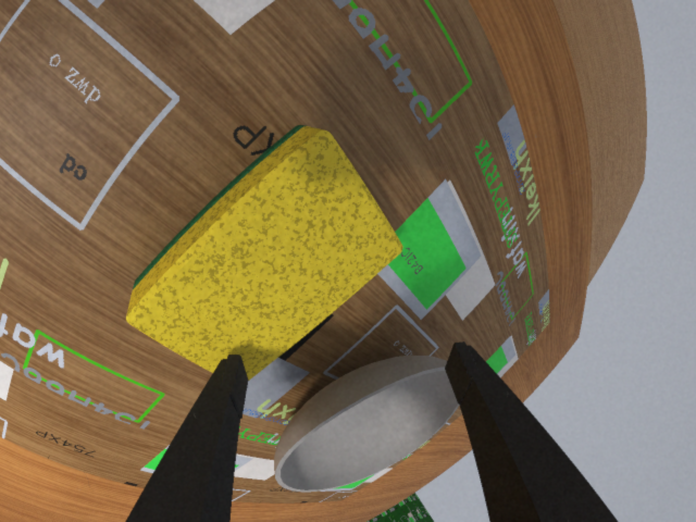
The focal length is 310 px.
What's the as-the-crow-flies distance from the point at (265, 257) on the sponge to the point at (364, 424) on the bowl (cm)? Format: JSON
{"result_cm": 18.6}

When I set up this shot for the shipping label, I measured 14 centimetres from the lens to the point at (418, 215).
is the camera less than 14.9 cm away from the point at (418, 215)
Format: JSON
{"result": true}

